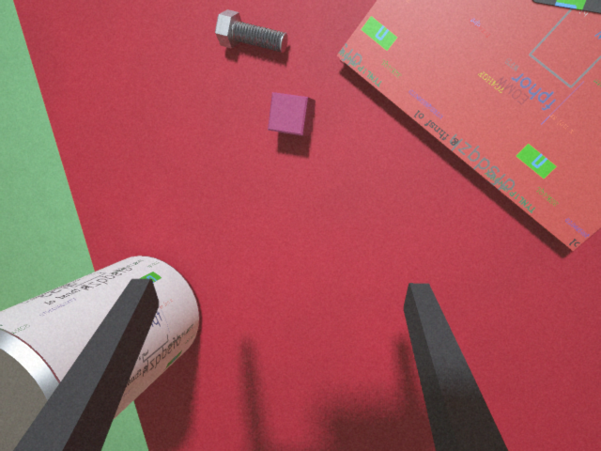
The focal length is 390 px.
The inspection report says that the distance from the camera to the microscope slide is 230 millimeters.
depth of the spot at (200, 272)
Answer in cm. Approx. 25.1 cm.
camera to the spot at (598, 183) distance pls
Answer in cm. Approx. 17.5 cm.
